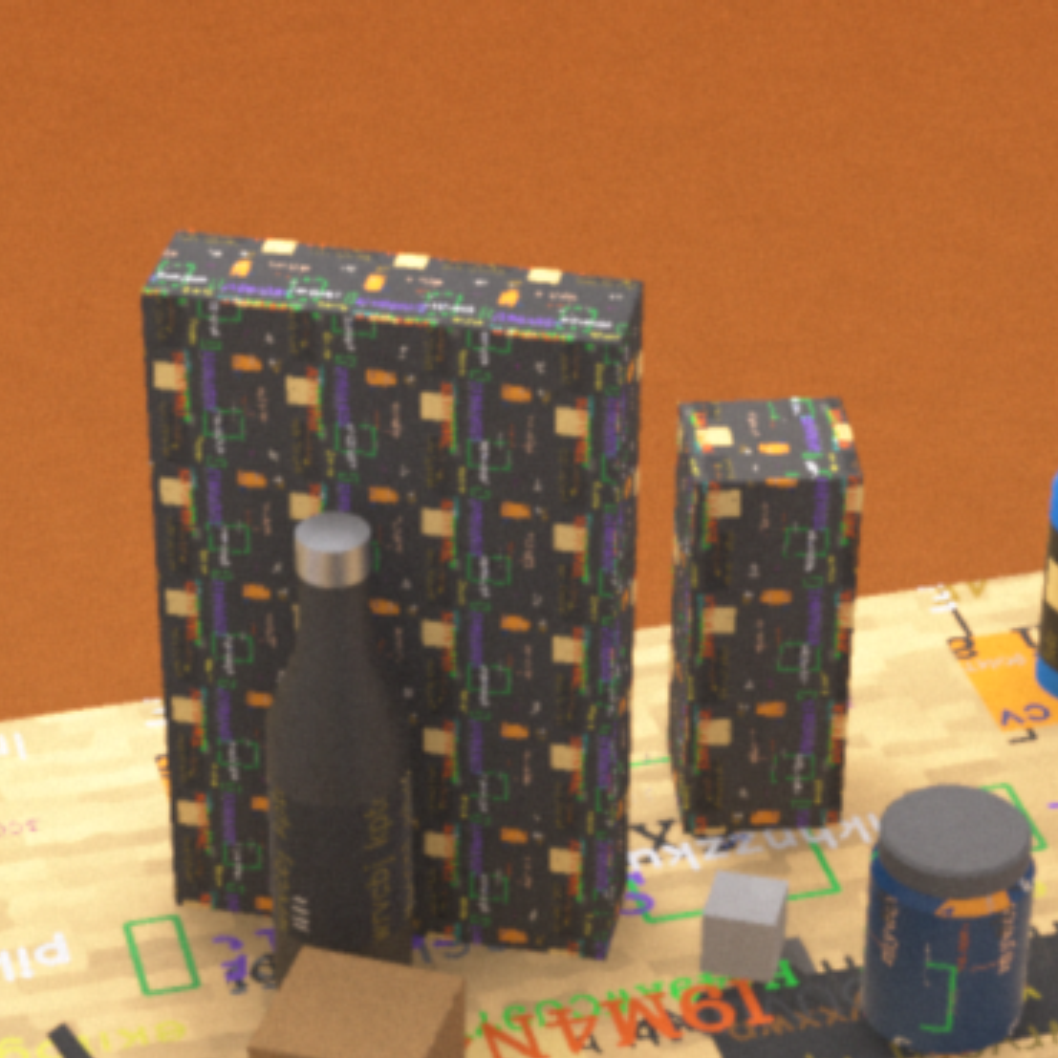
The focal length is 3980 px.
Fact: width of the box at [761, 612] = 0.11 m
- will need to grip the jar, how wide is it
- 0.09 m.
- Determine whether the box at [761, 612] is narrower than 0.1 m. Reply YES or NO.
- NO.
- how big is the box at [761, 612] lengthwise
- 0.27 m.
